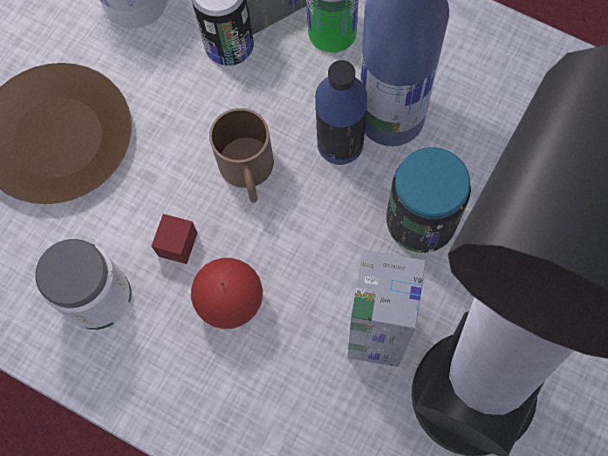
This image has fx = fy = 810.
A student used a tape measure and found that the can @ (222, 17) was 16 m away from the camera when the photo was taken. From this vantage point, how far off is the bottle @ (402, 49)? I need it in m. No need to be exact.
0.83 m
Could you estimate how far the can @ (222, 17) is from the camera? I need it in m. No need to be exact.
That 16 m doesn't fit this picture. I'd estimate 0.98 m.
